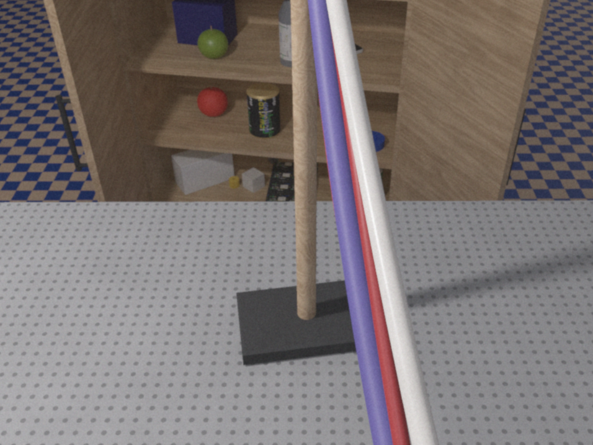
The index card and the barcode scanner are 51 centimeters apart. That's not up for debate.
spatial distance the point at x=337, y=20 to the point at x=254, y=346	29 centimeters
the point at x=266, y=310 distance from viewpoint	50 centimeters
